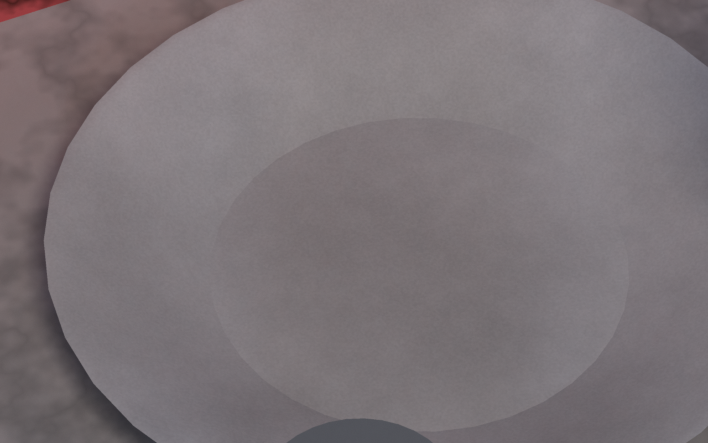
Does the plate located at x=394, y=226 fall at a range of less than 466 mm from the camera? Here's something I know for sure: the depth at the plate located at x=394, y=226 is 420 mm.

yes

